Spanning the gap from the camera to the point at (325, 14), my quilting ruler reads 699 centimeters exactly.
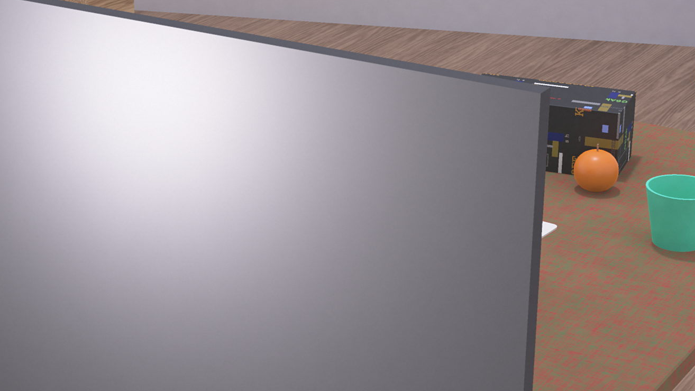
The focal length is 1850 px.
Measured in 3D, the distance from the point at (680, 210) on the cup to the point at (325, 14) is 423 centimeters.
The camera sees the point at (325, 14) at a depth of 699 centimeters.
